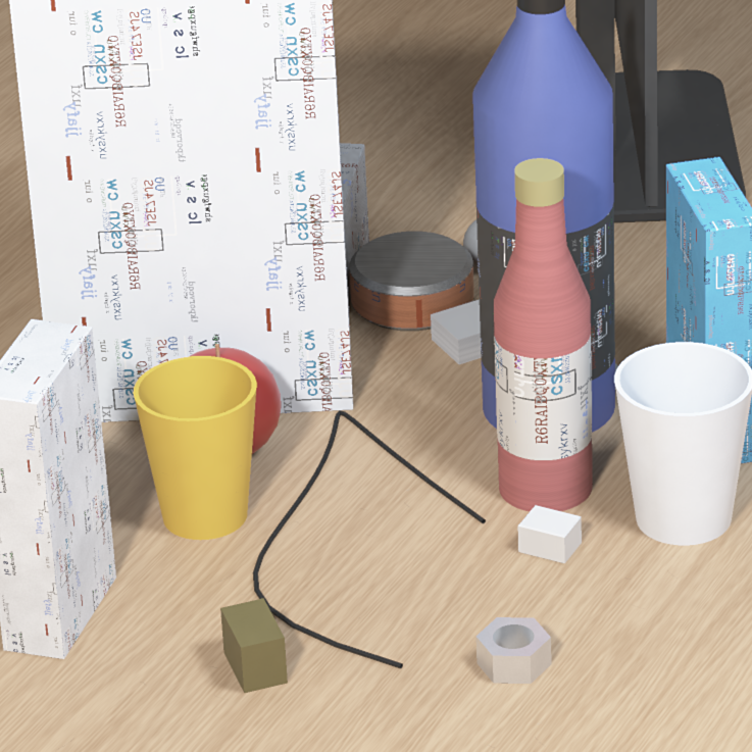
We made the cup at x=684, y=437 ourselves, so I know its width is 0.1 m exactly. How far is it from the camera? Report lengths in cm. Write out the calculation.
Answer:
Actual size: about 10.0 cm, as given
Edges: (622, 433), (742, 452)
Apparent size = sqrt((742 - 622)^2 + (452 - 433)^2) = 121 px
Focal length: about 3660 px
Depth = focal length * actual size / apparent size = 3660 * 10.0 / 121 = 302.5 cm
